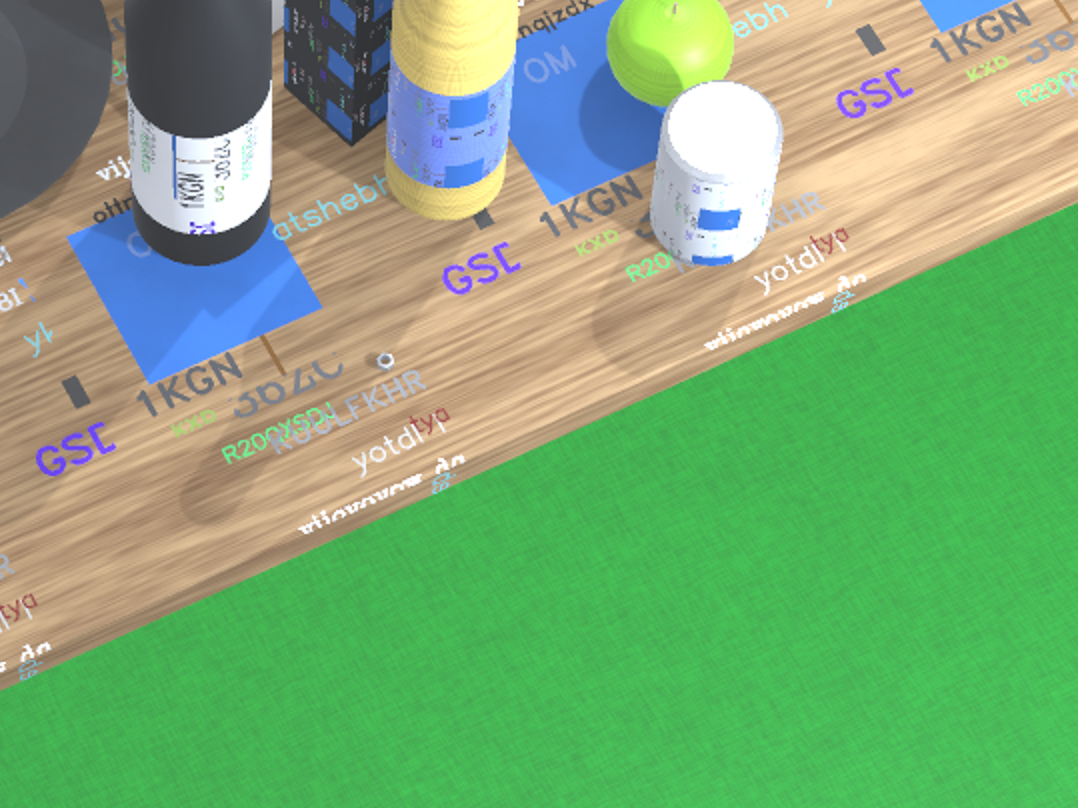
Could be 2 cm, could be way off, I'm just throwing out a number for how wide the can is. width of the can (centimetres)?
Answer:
My estimate is 7 cm.
